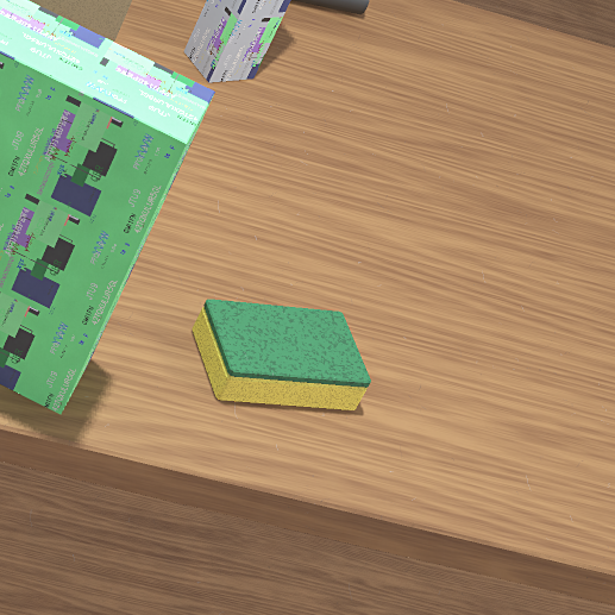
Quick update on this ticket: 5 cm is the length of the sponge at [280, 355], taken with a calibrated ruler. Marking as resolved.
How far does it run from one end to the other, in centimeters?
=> 5
